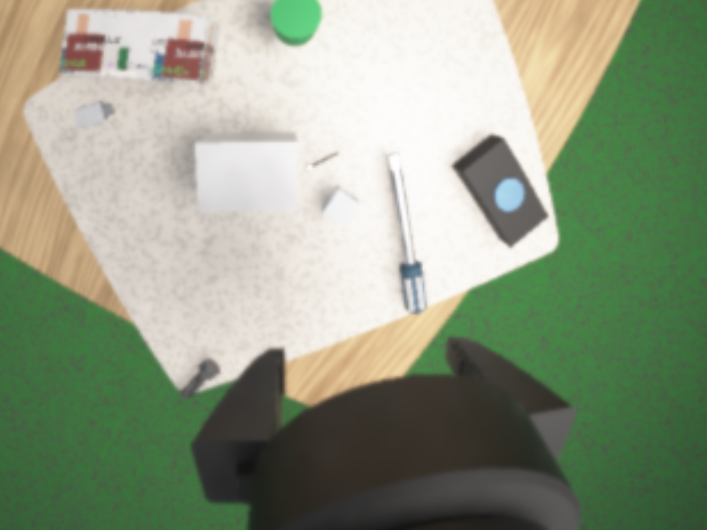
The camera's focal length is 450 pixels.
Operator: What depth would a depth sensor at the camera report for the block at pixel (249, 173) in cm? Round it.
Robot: 25
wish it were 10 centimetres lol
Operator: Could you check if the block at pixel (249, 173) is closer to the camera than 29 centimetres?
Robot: Yes
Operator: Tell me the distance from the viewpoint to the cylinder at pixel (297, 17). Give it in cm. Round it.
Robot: 22
